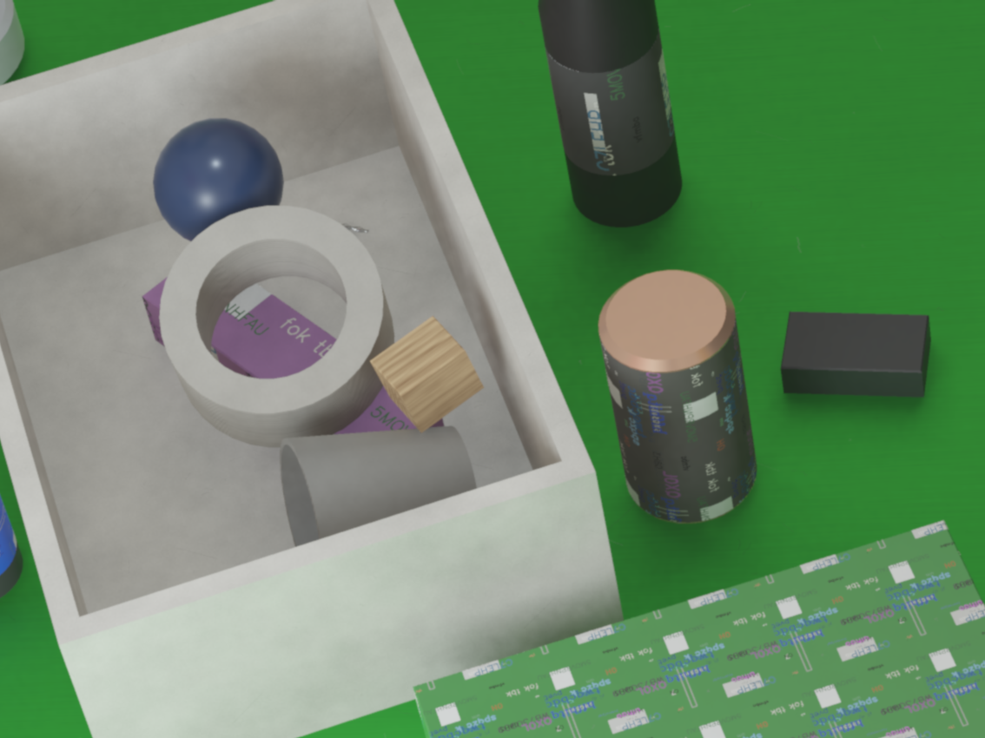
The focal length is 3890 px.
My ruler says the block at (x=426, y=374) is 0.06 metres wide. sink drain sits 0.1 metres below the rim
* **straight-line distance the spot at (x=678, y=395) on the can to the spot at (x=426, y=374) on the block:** 0.17 metres
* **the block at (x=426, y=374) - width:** 0.06 metres
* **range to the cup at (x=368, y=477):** 2.6 metres
